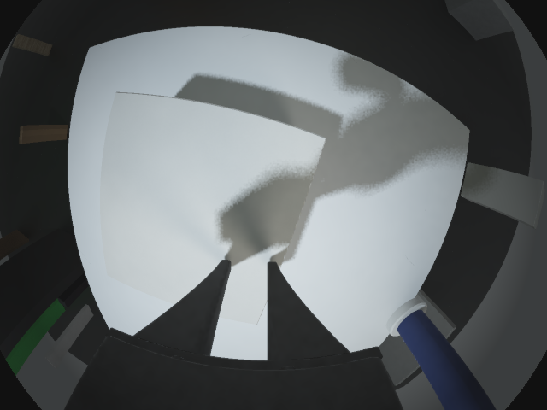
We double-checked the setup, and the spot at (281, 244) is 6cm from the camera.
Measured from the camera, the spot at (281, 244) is 6cm away.
